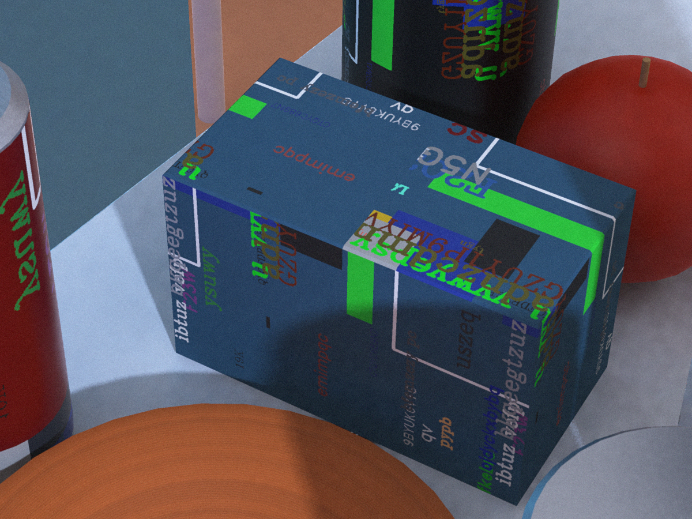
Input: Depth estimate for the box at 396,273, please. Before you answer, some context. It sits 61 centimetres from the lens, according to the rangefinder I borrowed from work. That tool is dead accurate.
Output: It's 61 centimetres away.
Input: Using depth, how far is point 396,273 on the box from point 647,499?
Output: I get 17.2 centimetres.
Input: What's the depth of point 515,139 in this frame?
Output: The camera is 76.2 centimetres from point 515,139.
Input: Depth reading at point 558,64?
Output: That's 84.4 centimetres.
